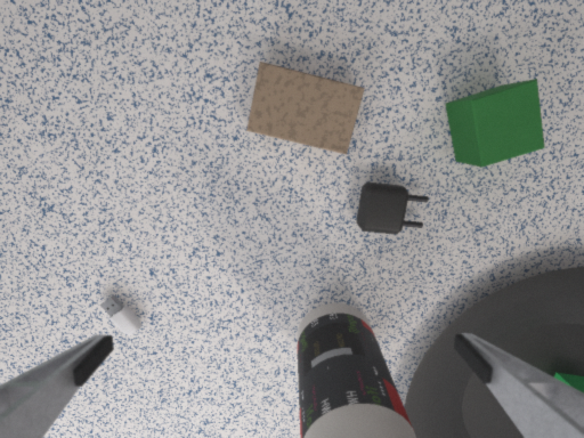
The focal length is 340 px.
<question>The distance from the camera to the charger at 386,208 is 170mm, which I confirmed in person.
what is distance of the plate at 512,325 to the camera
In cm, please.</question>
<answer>19.8 cm</answer>
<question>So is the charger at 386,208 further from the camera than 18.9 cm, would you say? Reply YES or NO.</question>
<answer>NO</answer>
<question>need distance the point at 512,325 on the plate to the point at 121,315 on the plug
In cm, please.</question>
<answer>22.5 cm</answer>
